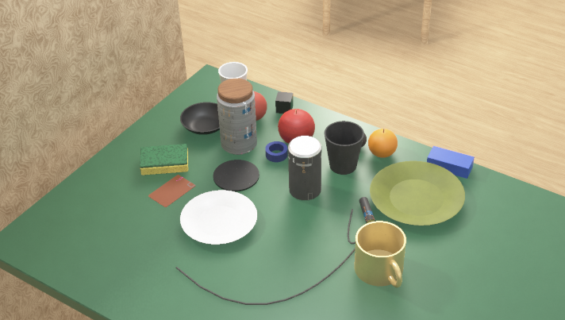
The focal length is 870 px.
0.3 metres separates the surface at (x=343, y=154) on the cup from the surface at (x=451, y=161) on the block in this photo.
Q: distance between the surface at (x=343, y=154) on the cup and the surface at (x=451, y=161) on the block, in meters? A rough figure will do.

0.3

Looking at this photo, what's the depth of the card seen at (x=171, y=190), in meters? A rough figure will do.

2.4

